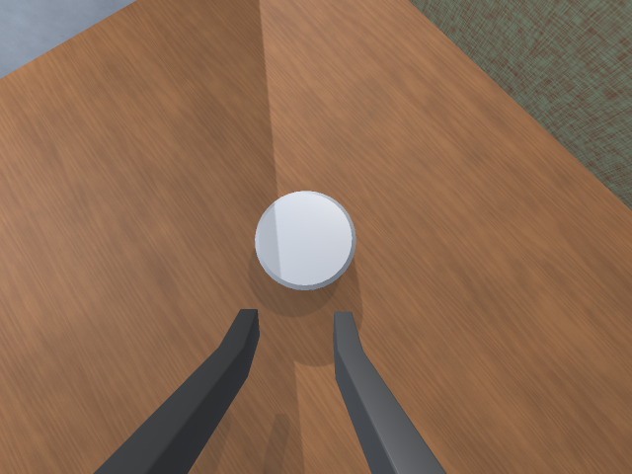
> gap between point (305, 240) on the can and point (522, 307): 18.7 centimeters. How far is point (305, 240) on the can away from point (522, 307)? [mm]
187 mm
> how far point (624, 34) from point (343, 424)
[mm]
531 mm
